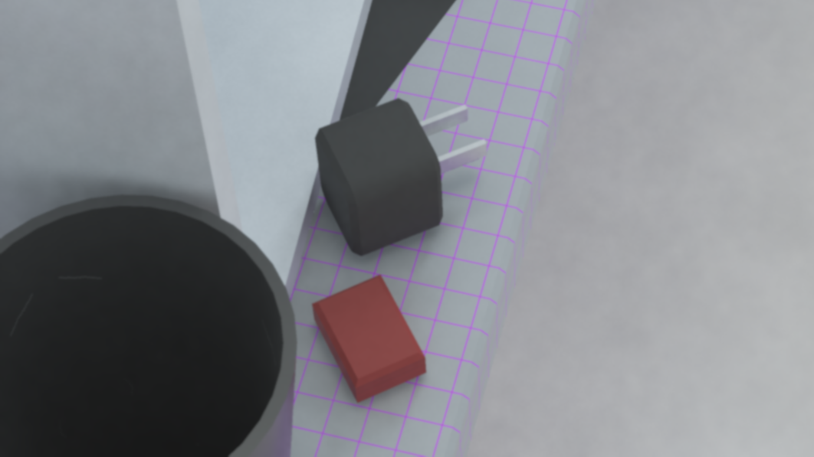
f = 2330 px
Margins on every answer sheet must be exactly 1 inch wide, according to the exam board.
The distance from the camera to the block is 25 inches.
